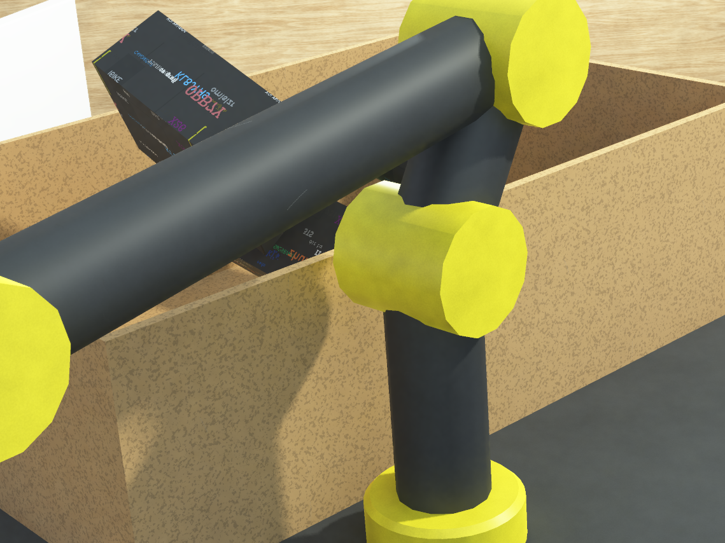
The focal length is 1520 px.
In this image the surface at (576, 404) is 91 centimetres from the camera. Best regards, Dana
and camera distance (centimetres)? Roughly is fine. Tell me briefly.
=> 91 centimetres, as you mentioned.
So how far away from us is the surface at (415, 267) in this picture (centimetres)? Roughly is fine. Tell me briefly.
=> 69 centimetres from the camera.
